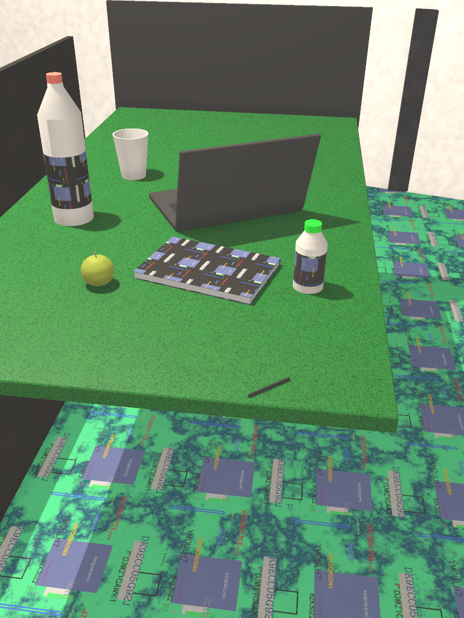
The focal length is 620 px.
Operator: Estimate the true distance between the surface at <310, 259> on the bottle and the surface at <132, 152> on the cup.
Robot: ~67.2 centimeters
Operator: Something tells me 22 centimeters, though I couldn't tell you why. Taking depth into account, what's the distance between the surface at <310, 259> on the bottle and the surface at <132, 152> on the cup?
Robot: ~67.2 centimeters
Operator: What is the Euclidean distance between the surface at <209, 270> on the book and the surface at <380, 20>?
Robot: ~305.1 centimeters
